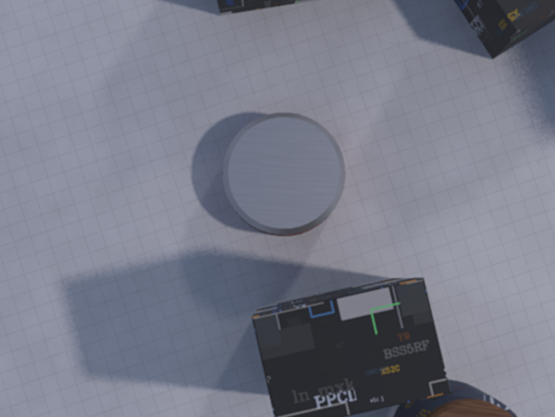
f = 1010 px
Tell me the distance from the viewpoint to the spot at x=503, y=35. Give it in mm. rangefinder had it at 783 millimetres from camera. 783
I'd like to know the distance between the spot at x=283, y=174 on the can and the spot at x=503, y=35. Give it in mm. 202
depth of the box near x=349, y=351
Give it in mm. 632
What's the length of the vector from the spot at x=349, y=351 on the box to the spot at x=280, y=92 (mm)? 284
